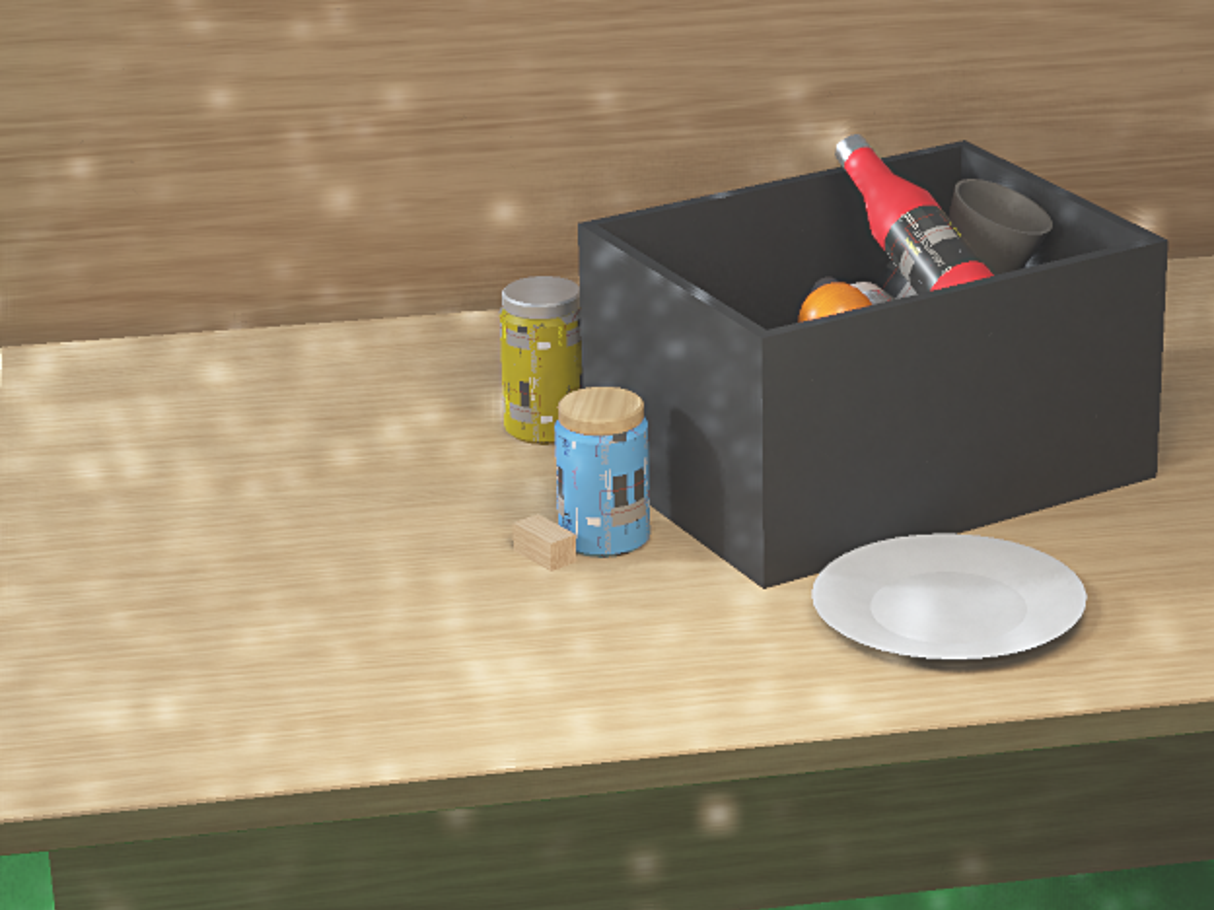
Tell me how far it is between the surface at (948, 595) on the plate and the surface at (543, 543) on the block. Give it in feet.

Approximately 1.1 feet.

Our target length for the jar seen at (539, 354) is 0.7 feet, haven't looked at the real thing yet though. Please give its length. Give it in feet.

Approximately 0.5 feet.

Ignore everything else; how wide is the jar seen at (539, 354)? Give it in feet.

Approximately 0.2 feet.

